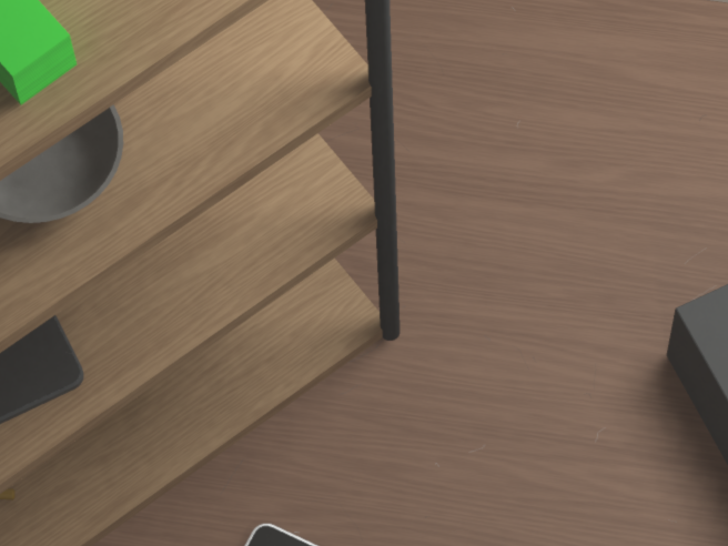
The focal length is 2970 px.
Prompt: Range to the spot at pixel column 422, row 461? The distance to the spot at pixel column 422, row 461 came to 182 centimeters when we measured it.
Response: 182 centimeters

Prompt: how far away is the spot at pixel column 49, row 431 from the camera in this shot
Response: 164 centimeters

